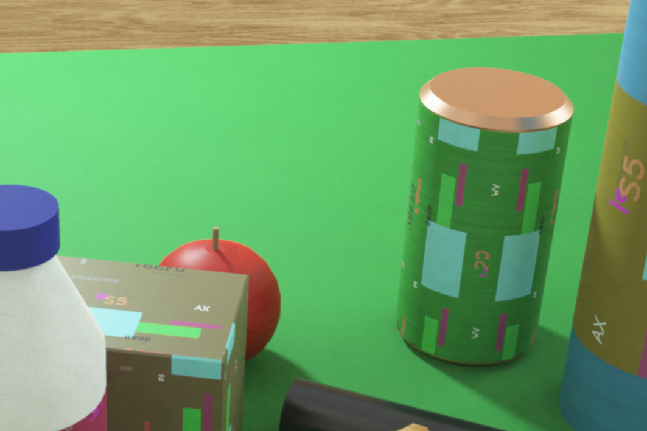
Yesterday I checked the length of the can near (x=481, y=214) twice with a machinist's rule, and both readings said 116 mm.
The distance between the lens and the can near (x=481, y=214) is 496 mm.
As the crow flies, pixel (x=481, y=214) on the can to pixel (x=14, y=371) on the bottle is 217 mm.
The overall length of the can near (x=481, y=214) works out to 116 mm.
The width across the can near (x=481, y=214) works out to 56 mm.
